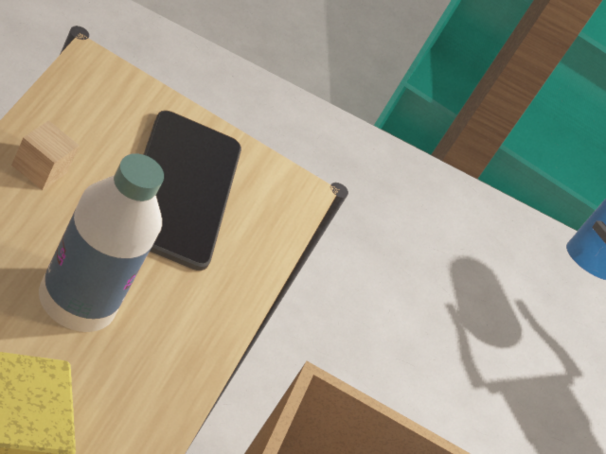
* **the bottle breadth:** 6 cm
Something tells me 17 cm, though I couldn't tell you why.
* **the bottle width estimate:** 6 cm
